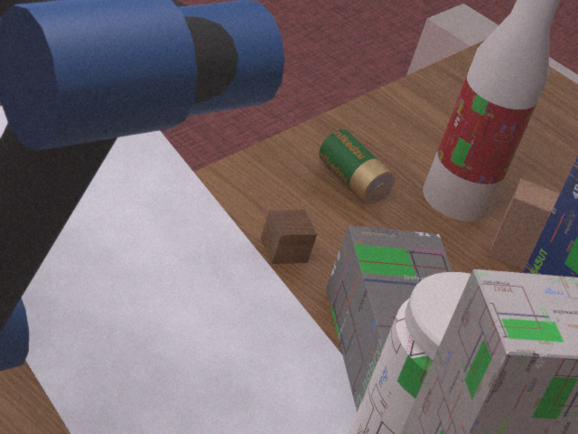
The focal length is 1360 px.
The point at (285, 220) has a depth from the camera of 1.02 m.
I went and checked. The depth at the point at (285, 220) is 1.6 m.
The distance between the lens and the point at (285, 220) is 1.6 m.
